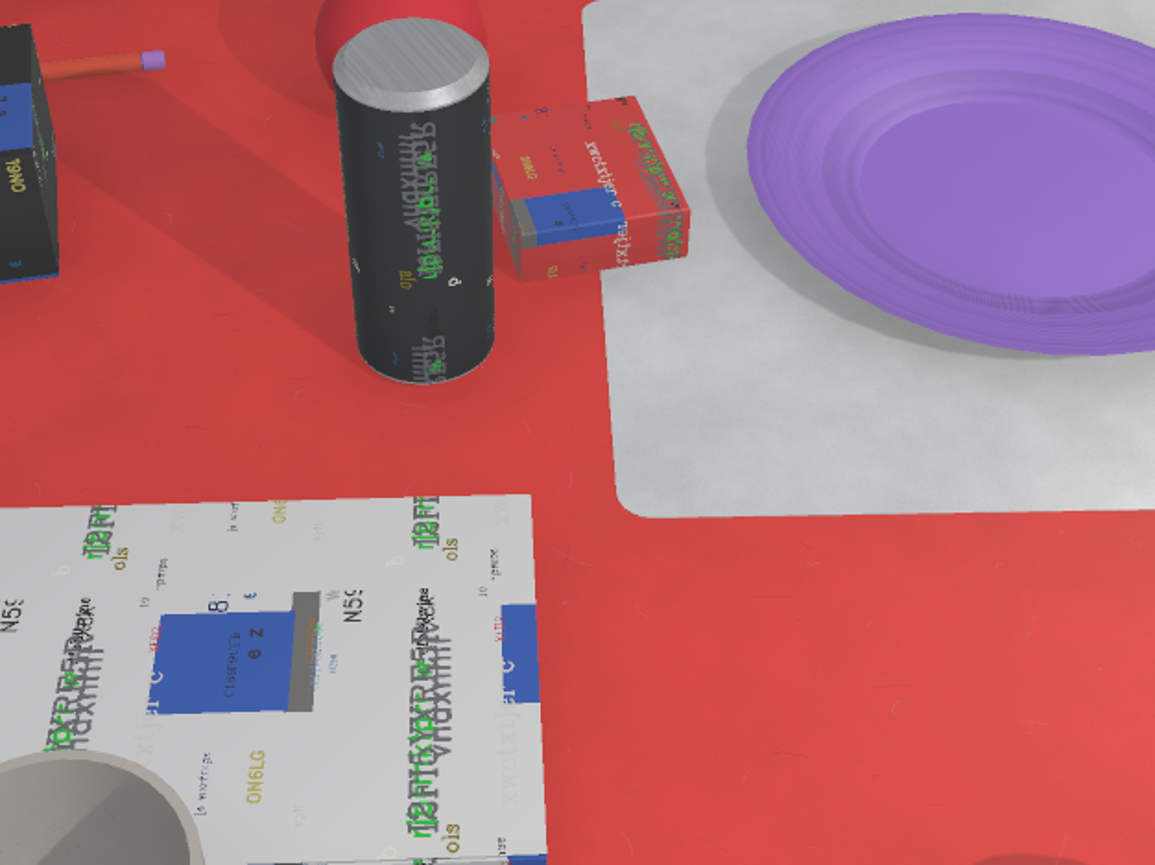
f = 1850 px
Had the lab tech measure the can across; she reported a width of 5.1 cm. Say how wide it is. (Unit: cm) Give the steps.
Real size ≈ 5.1 cm (from the question)
So the width is 5.1 cm.
